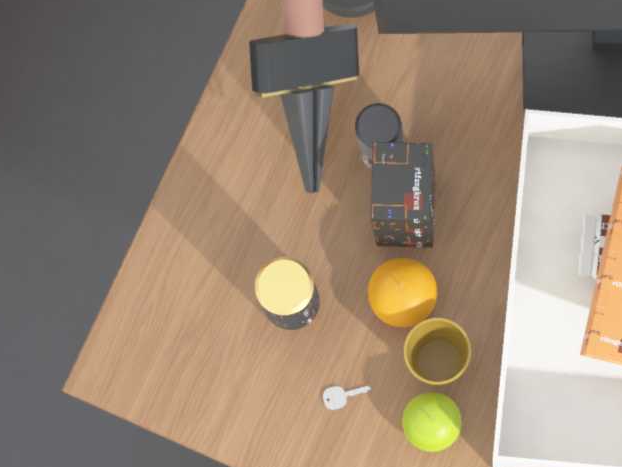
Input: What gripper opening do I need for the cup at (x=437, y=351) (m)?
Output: 0.08 metres
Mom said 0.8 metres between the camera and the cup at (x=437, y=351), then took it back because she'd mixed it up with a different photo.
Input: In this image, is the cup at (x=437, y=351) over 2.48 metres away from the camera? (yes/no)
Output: Yes
